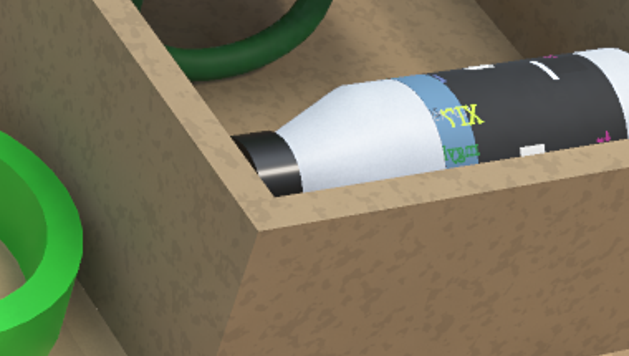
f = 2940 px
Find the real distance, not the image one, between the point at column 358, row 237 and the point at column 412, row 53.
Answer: It comes to 0.19 meters.
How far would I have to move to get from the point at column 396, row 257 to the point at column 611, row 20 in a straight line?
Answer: Around 0.171 meters, point to point.
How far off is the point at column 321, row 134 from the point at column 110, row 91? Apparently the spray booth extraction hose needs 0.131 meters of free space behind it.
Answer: Around 0.066 meters, point to point.
